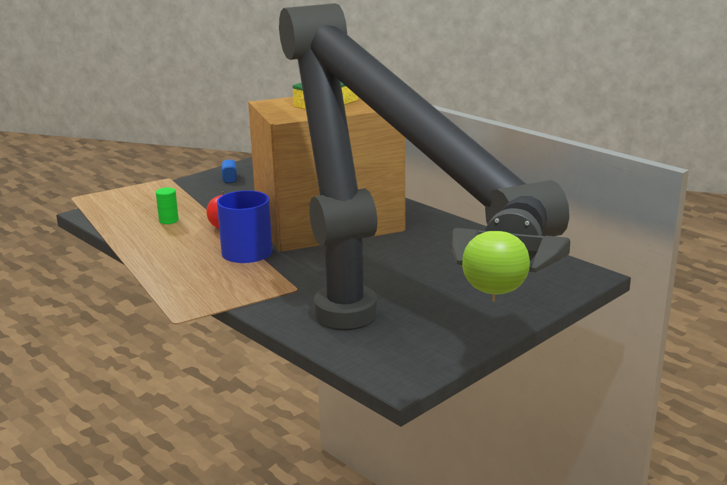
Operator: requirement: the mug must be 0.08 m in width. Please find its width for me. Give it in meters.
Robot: I'd say 0.09 m.
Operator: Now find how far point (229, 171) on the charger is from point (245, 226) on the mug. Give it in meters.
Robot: approx 0.41 m
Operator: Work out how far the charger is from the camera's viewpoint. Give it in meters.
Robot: The camera is 1.97 m from the charger.
